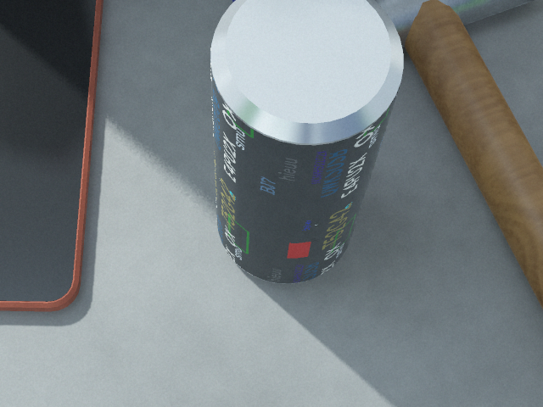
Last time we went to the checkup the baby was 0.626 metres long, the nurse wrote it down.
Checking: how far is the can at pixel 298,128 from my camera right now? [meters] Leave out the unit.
0.269
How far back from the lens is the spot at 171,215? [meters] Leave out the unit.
0.4
